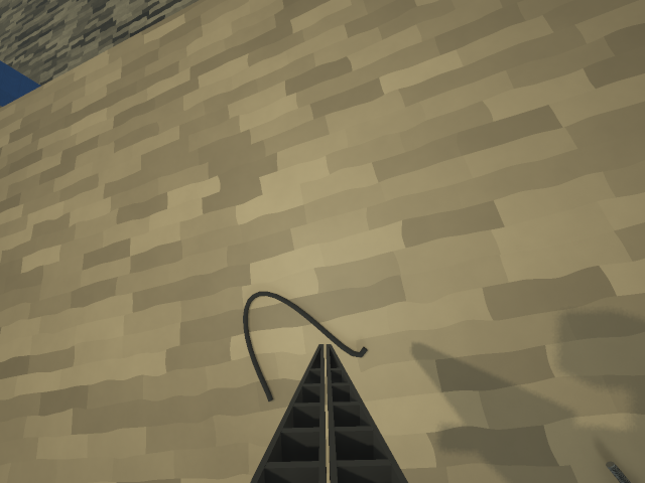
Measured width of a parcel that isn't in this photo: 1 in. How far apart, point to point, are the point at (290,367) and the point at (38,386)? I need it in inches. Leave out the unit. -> 15
